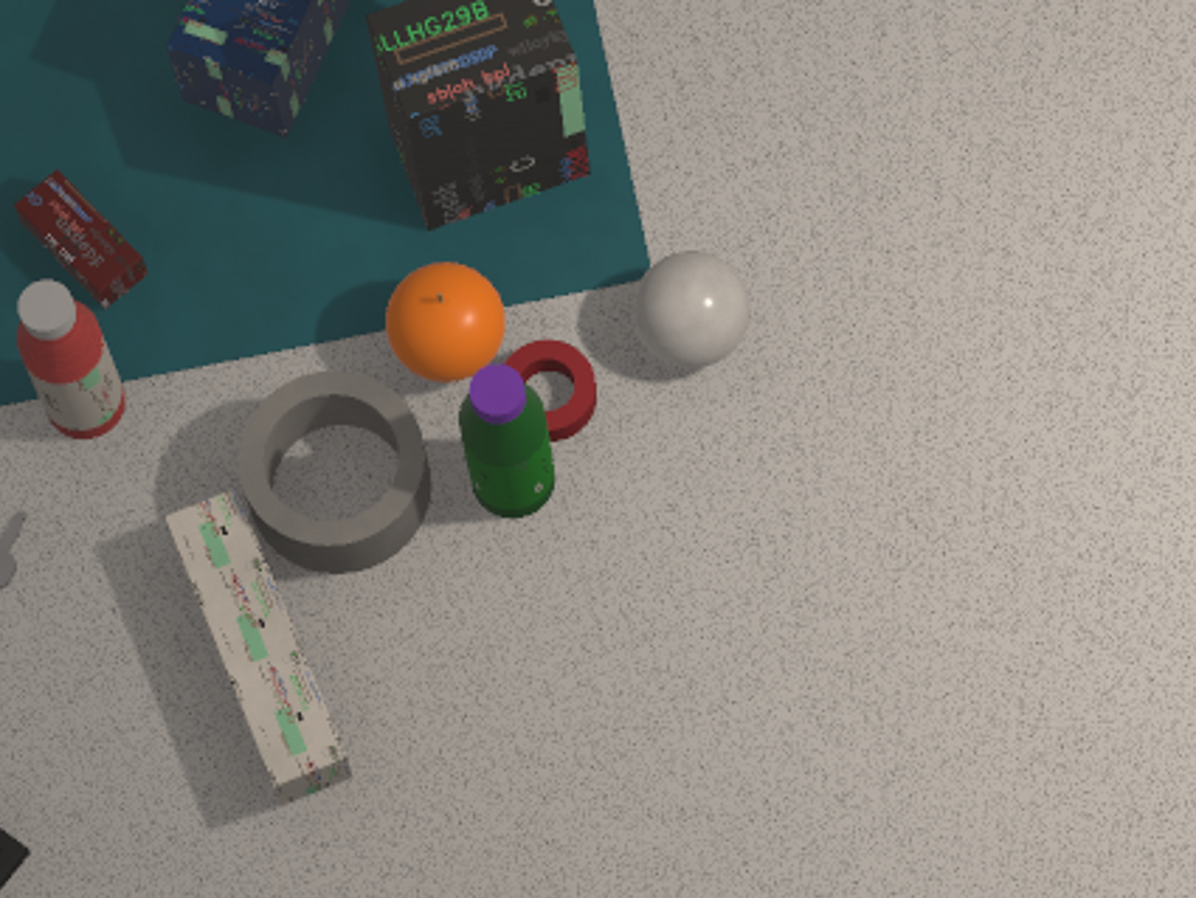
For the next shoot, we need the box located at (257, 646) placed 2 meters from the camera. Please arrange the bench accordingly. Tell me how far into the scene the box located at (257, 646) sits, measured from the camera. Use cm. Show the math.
True size: about 4.2 cm
Edge pixels: (224, 660), (295, 631)
Apparent size = sqrt((295 - 224)^2 + (660 - 631)^2) = 77 px
Focal length: about 4680 px
Distance from the camera = focal length * true size / apparent size = 4680 * 4.2 / 77 = 255.3 cm
